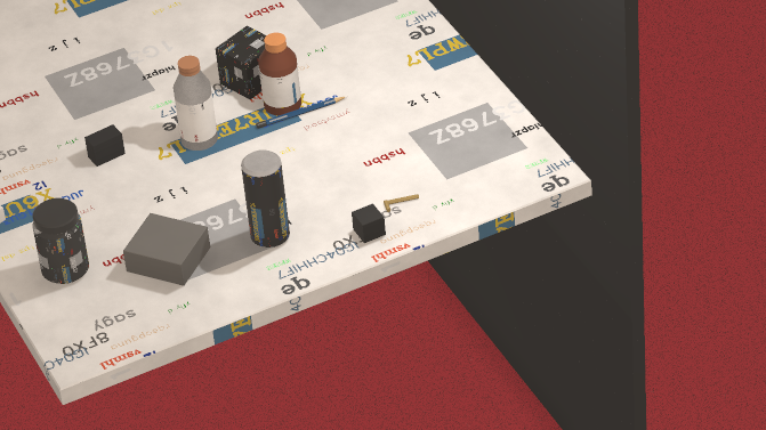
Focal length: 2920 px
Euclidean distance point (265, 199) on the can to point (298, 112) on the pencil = 29 cm
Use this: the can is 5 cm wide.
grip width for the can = 5 cm
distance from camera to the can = 365 cm
